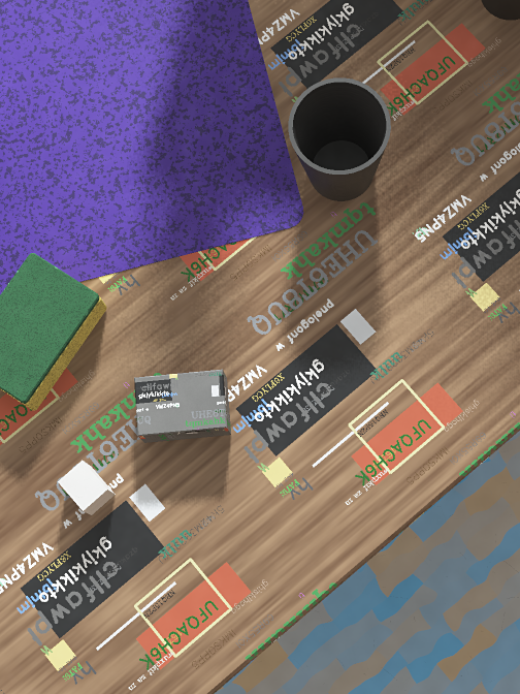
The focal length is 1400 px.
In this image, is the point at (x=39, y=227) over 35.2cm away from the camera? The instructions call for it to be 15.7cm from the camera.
yes

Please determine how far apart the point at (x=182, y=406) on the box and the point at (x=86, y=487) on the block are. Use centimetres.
8.6cm

